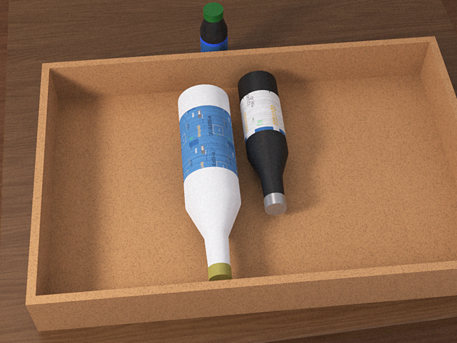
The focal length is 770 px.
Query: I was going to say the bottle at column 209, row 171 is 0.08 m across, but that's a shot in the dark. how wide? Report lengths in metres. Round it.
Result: approx. 0.07 m
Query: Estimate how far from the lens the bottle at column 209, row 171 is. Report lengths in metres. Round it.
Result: approx. 1.03 m
